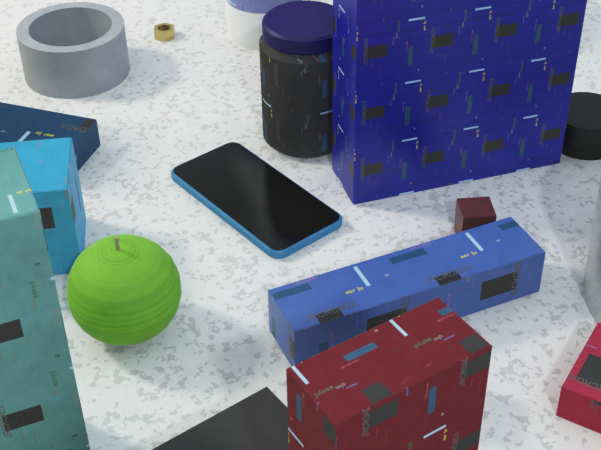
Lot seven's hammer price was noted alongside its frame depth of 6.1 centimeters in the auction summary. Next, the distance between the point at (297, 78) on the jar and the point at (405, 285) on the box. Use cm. 21.6 cm.
